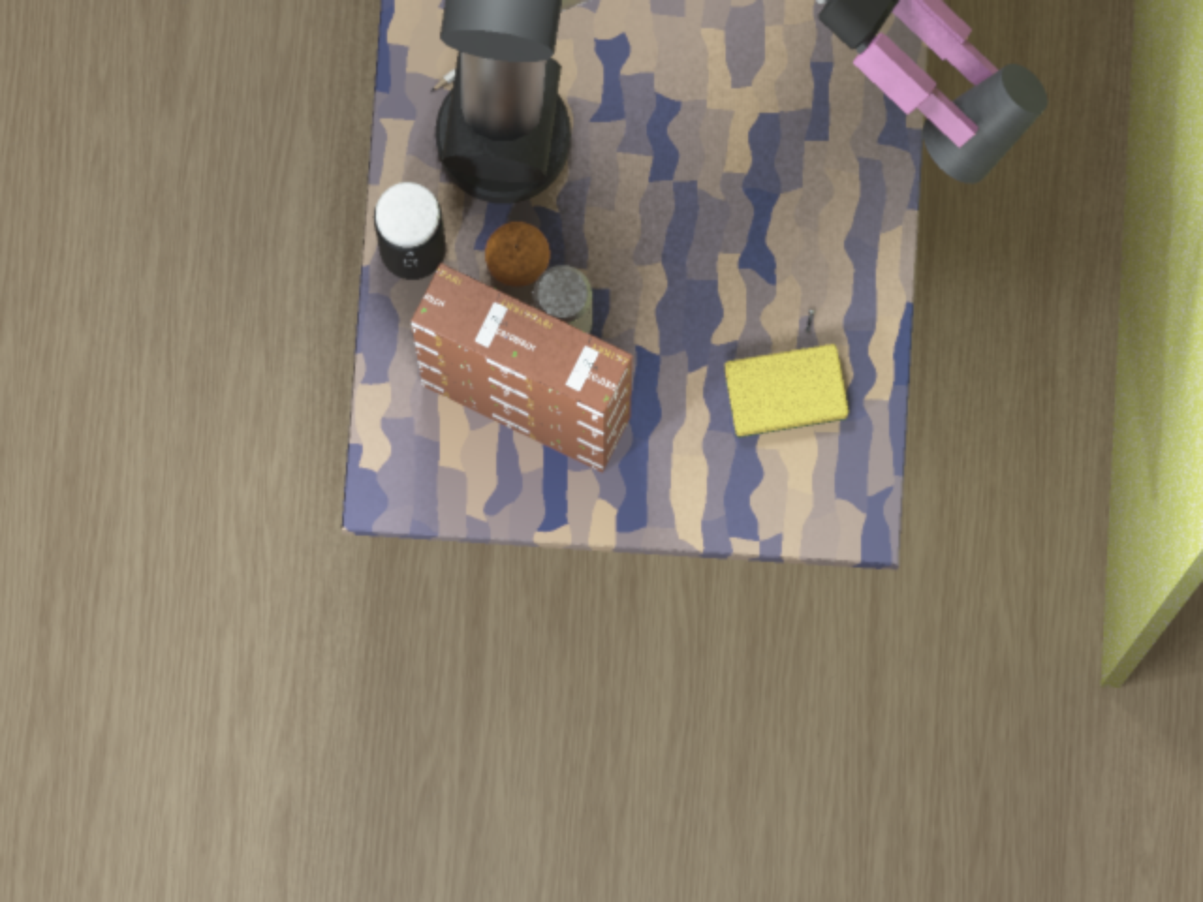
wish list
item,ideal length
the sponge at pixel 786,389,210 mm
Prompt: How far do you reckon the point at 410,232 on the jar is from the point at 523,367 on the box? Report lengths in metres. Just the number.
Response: 0.24

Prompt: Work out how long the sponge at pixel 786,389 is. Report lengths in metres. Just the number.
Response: 0.1

